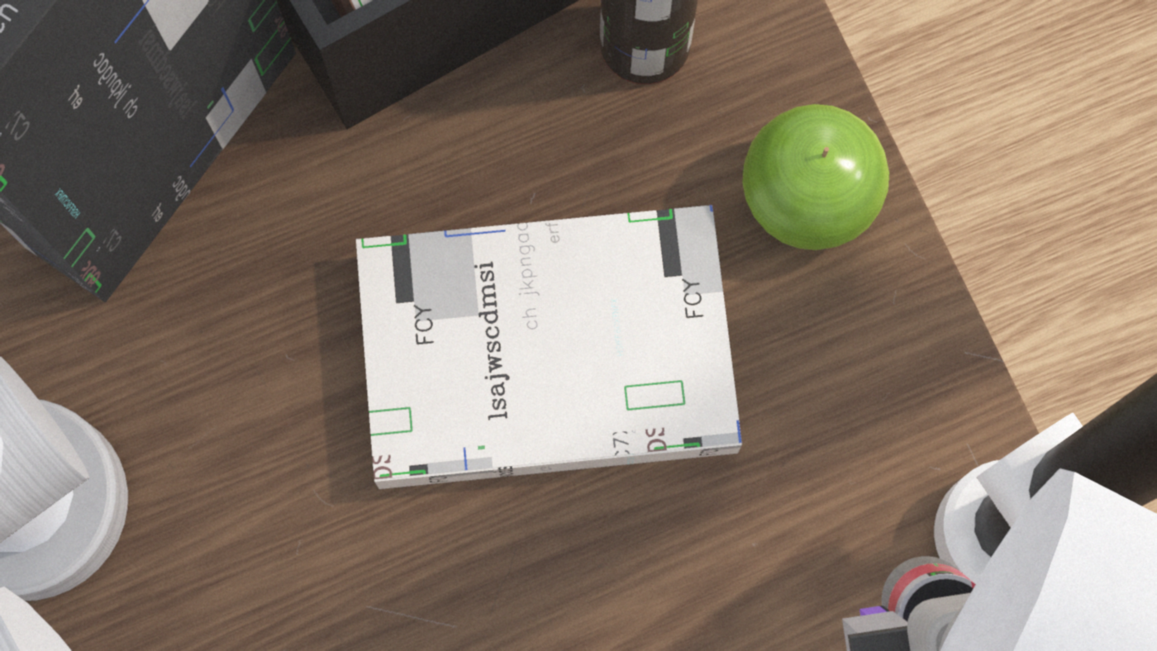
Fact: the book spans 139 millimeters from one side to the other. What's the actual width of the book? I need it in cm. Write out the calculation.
Actual span = 13.9 cm (as stated)
There's nothing to calculate: the width is 13.9 cm.
